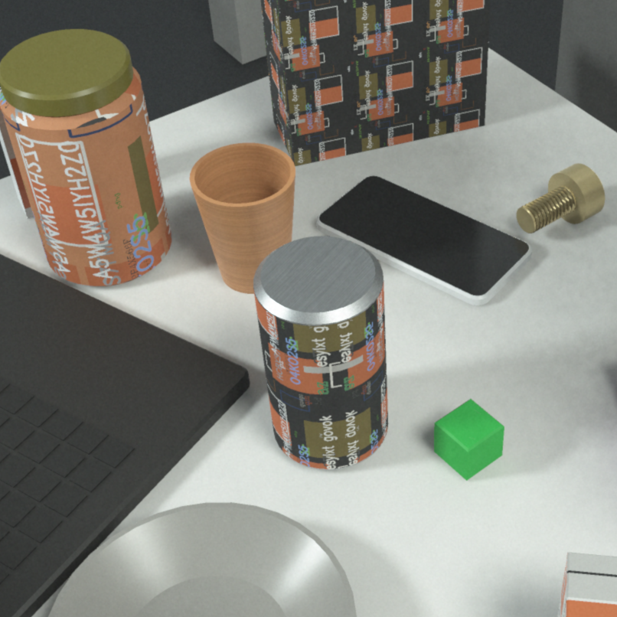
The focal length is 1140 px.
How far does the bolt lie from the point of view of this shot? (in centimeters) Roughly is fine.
78
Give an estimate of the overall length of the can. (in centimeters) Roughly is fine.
13
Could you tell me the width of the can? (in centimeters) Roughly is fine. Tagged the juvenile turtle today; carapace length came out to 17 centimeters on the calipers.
6
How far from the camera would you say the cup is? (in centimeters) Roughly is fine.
69
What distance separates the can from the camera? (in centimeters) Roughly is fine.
57
